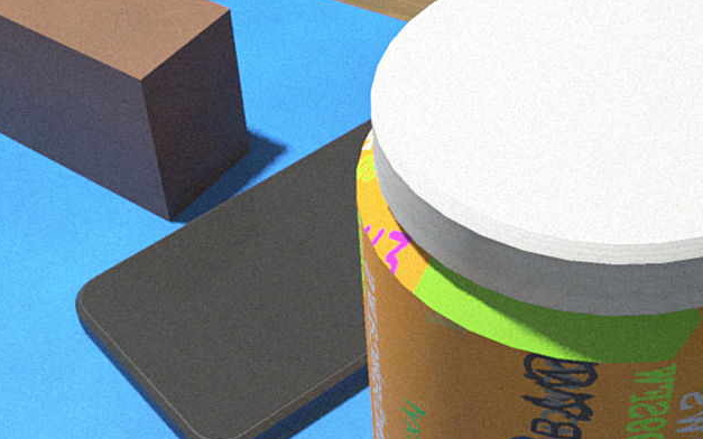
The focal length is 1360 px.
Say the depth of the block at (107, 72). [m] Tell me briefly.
Looks like 0.355m.
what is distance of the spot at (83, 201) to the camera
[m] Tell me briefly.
Approximately 0.392m.
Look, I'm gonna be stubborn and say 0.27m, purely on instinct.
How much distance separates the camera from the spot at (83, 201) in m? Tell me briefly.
I'd say 0.392m.
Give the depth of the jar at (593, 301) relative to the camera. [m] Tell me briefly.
Roughly 0.2m.
